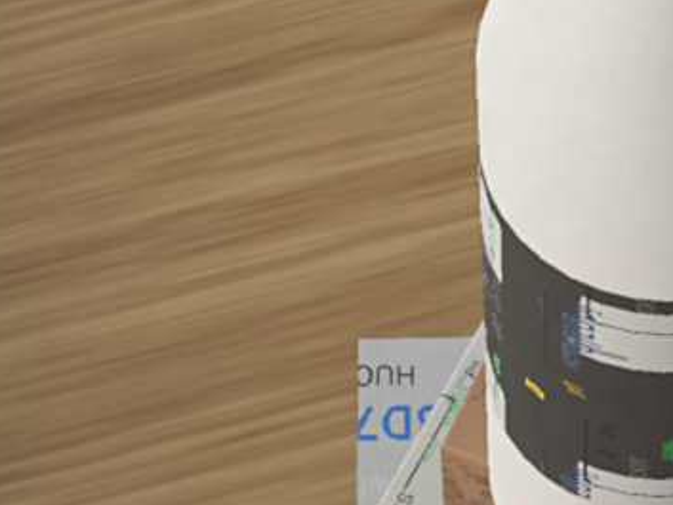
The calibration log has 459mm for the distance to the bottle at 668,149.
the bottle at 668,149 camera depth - 459mm
